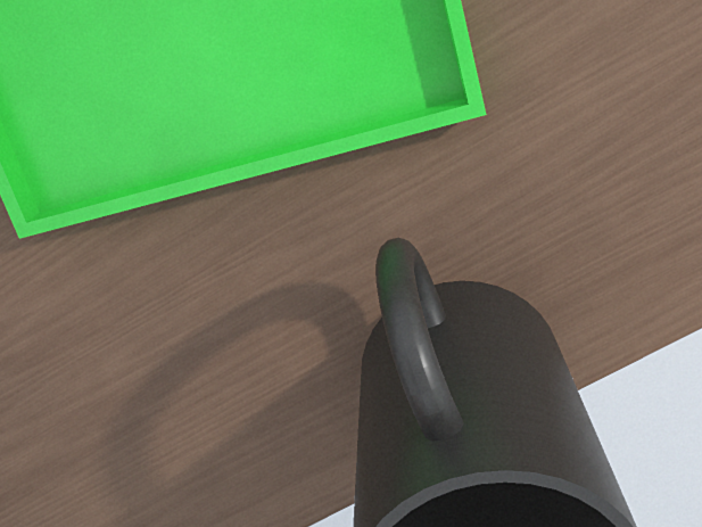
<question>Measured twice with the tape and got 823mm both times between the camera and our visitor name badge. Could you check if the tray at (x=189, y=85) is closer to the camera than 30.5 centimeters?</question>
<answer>yes</answer>
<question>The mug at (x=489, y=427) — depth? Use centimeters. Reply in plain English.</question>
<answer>19.8 centimeters from the camera.</answer>
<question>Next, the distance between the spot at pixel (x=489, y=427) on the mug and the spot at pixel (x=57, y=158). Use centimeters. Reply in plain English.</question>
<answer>Just about 16.3 centimeters.</answer>
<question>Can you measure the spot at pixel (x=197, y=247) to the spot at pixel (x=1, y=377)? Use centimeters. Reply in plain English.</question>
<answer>Somewhere around 9 centimeters.</answer>
